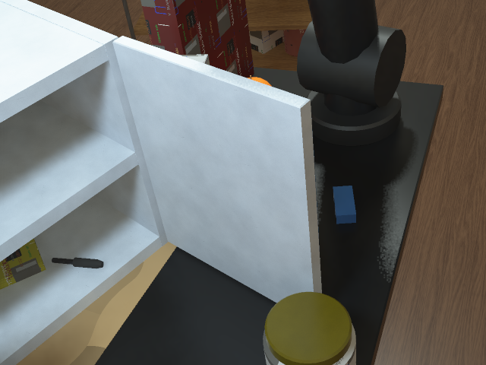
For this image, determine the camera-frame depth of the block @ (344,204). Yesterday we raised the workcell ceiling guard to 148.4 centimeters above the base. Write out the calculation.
True span: about 2.5 cm
Edges: (334, 205), (354, 203)
Span in the image = sqrt((354 - 334)^2 + (205 - 203)^2) = 20 px
Focal length: about 650 px
Distance = focal length * true span / span in the image = 650 * 2.5 / 20 = 81.2 cm
